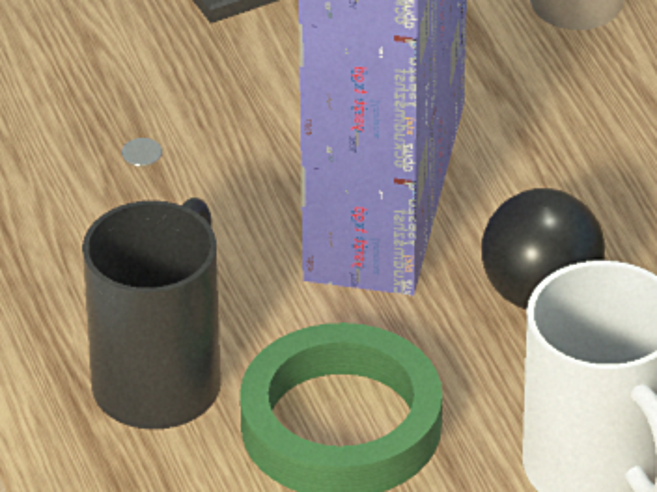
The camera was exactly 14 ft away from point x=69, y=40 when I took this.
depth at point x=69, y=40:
14 ft
